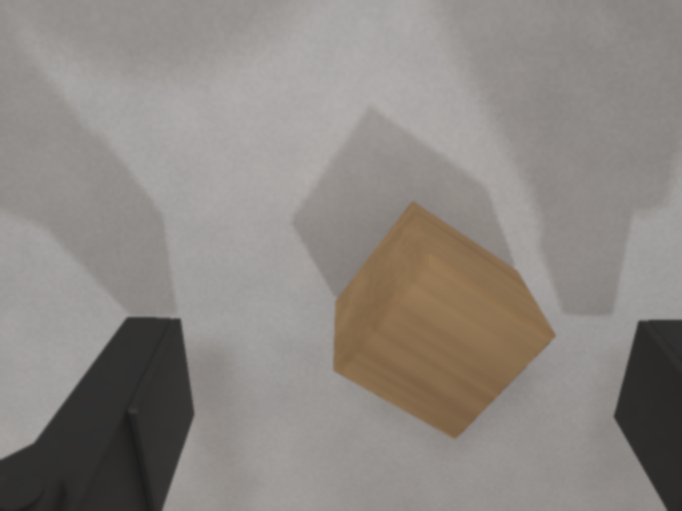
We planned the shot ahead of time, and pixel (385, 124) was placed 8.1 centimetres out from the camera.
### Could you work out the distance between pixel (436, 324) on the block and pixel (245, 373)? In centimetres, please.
3.9 centimetres.

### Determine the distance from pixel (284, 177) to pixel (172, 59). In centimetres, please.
2.1 centimetres.

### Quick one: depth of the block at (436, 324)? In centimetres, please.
7.1 centimetres.

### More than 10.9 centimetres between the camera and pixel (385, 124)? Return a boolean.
False

